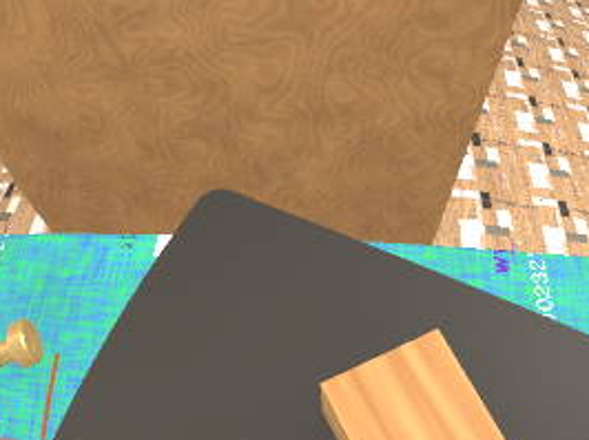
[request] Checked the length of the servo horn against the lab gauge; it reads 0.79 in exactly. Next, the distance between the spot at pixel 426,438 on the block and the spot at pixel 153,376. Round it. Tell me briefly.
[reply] It comes to 4 in.
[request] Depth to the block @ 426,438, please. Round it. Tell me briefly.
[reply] Its depth is about 5 in.
